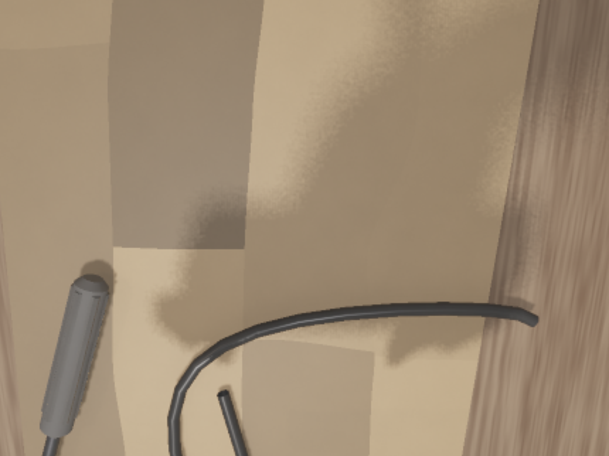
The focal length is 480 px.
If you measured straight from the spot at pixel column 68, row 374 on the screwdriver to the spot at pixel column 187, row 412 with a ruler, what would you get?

0.056 metres

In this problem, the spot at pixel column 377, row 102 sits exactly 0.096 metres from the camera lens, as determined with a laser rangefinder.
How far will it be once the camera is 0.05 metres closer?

0.046 metres

